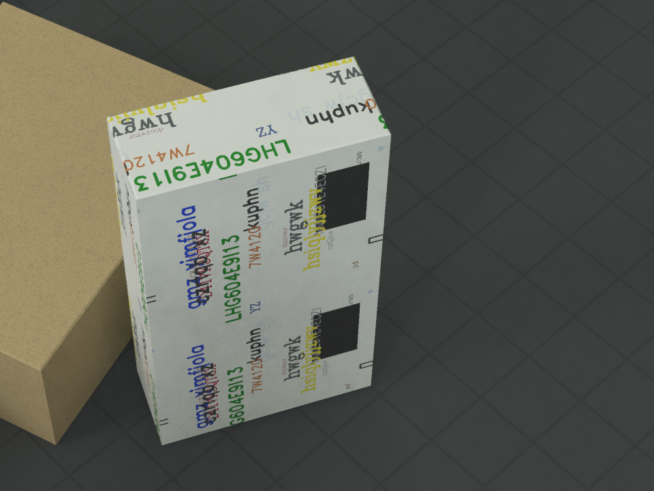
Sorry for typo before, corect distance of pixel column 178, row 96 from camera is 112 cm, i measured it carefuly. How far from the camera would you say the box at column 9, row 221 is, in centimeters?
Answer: 106 cm
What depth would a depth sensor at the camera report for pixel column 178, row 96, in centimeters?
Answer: 112 cm
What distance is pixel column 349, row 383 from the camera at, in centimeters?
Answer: 109 cm
